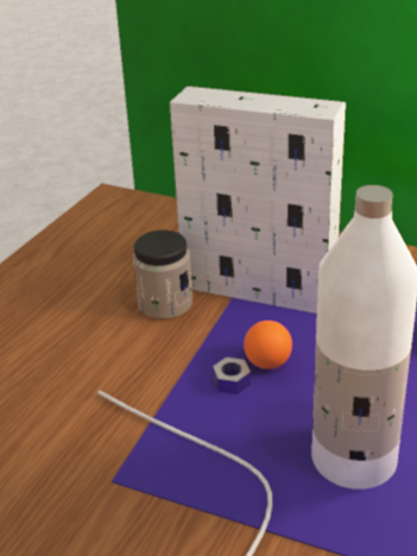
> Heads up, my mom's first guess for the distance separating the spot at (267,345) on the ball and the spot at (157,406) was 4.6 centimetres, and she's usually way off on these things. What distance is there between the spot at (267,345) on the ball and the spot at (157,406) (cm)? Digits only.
14.5
